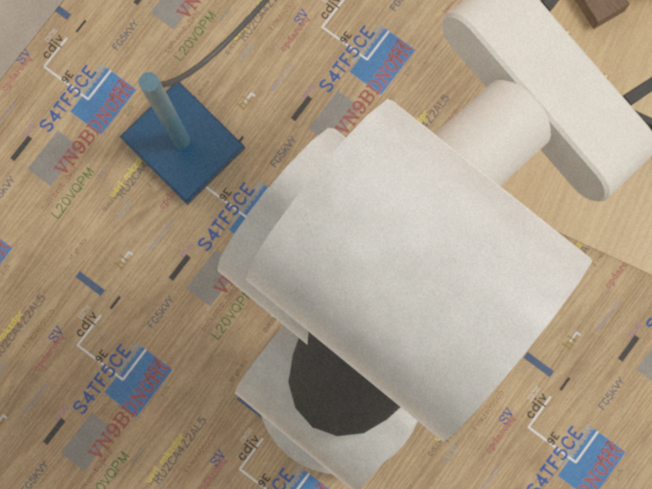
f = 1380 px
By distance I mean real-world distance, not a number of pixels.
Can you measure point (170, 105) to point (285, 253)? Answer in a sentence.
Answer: The direct distance between point (170, 105) and point (285, 253) works out to 484 millimeters.
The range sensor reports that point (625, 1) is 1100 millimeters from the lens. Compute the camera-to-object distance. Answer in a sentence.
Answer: The distance between the lens and point (625, 1) is 1100 millimeters.
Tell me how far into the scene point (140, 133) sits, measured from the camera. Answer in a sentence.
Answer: The distance from the camera to point (140, 133) is 1099 millimeters.
